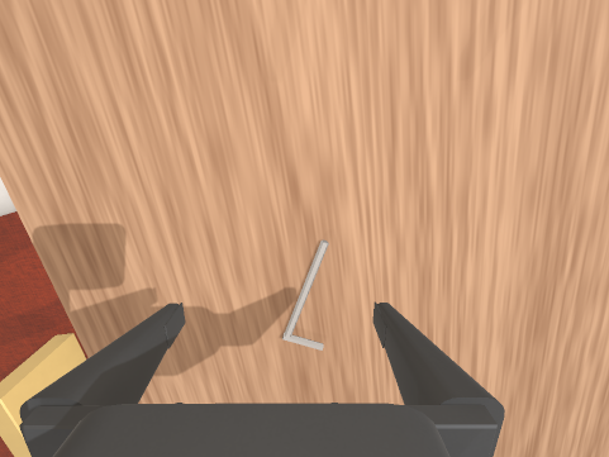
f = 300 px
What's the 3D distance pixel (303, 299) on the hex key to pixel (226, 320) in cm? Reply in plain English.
Taking depth into account, pixel (303, 299) on the hex key and pixel (226, 320) are 5.6 centimetres apart.

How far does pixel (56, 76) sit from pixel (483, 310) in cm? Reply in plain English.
Measured in 3D, the distance from pixel (483, 310) to pixel (56, 76) is 28.4 centimetres.

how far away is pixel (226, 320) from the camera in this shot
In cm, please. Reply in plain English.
The depth at pixel (226, 320) is 20.1 centimetres.

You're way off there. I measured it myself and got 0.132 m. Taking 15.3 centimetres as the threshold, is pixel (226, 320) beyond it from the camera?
no

